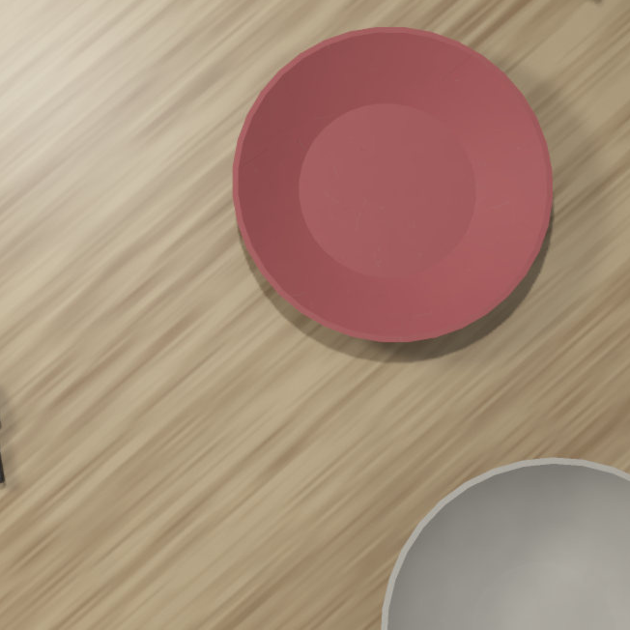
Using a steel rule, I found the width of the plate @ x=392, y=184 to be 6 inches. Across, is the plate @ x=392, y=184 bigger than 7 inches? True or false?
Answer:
false
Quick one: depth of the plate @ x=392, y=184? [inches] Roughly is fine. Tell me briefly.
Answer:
39 inches from the camera.
